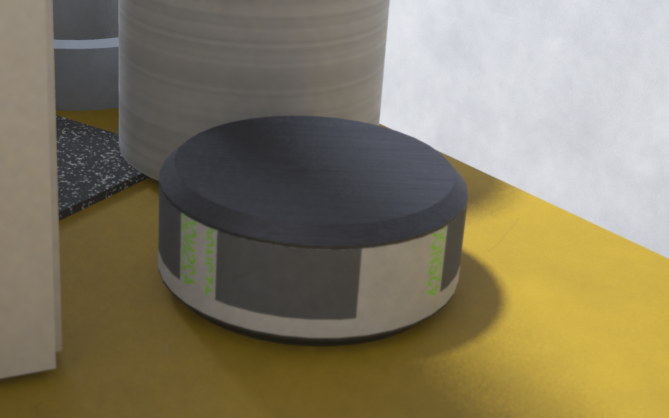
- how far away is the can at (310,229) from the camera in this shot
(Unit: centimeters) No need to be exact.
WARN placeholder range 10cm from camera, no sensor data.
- ~31cm.
